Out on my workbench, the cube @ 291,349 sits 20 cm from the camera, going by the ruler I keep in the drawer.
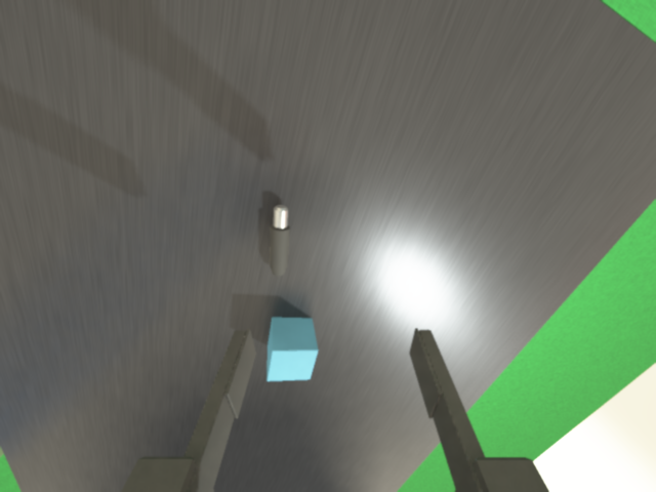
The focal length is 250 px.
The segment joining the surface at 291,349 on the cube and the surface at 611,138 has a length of 31 cm.
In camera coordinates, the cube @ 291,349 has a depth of 20 cm.
